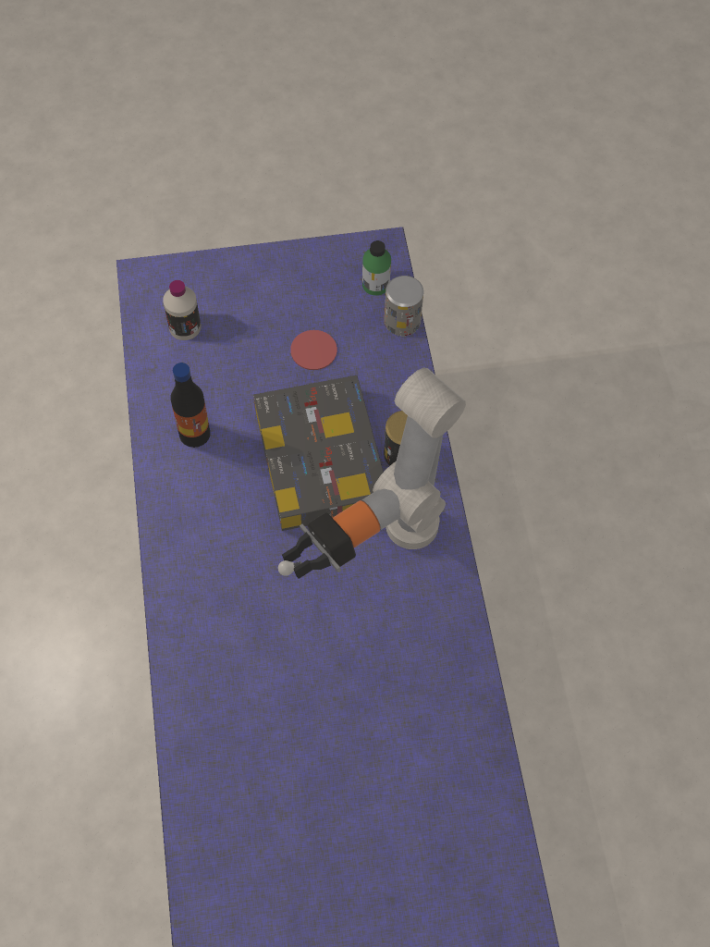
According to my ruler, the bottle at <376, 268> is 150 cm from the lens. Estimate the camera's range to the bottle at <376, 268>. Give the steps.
Depth ≈ 150.0 cm (given)
No estimate is needed, so the answer is 150.0 cm.
